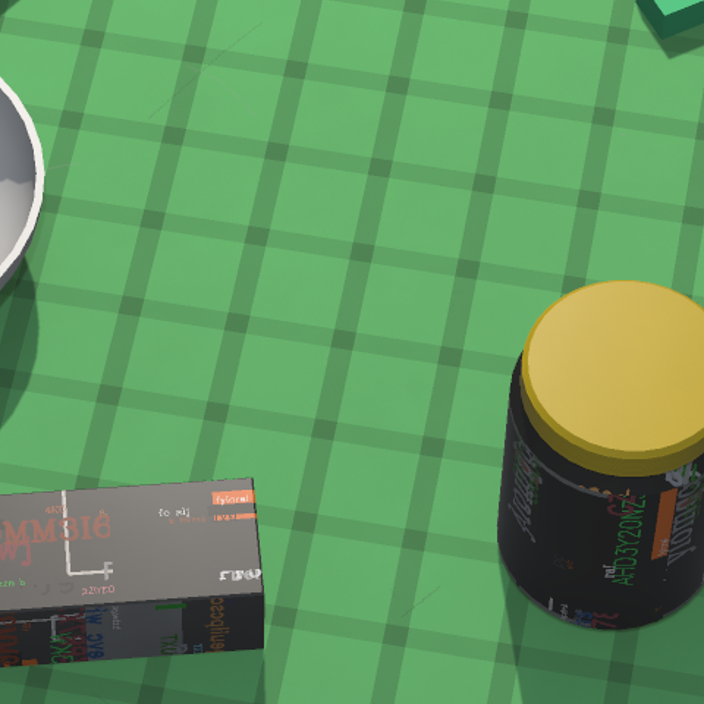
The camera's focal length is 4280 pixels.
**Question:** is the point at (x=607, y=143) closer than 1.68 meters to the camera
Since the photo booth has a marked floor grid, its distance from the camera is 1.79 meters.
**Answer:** No

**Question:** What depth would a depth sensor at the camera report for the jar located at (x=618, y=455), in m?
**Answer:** Depth: 1.56 meters.

